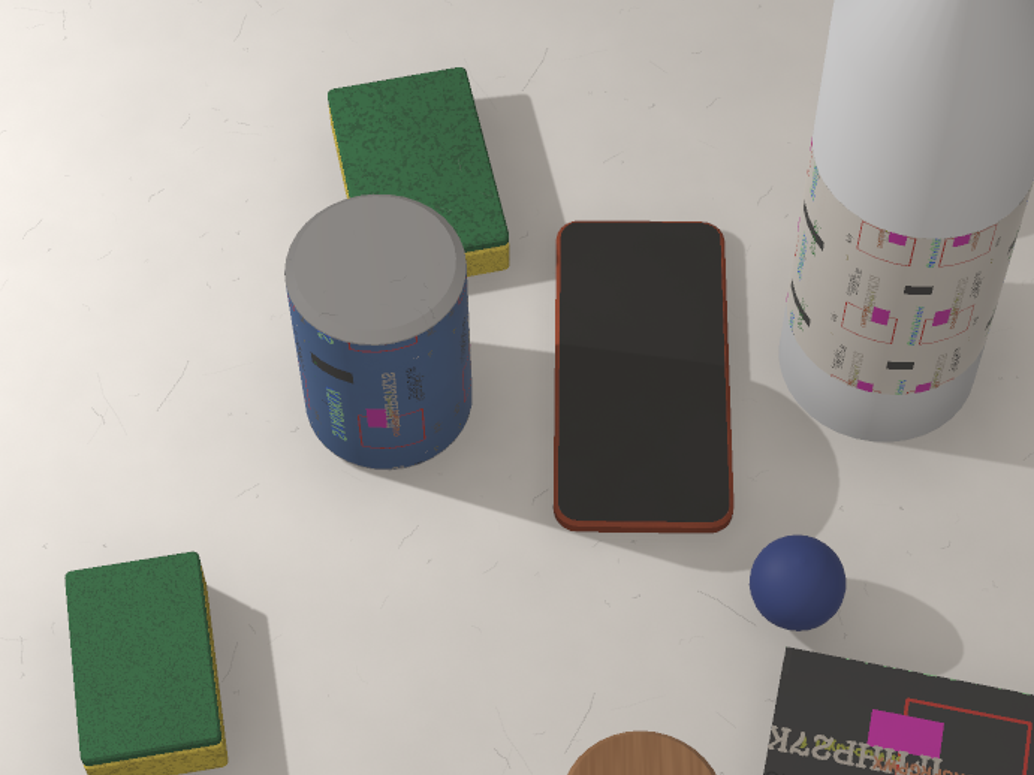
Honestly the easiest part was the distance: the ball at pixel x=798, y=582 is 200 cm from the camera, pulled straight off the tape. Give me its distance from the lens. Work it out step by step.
Depth ≈ 200.0 cm (your figure)
There's nothing to calculate: the depth is 200.0 cm.
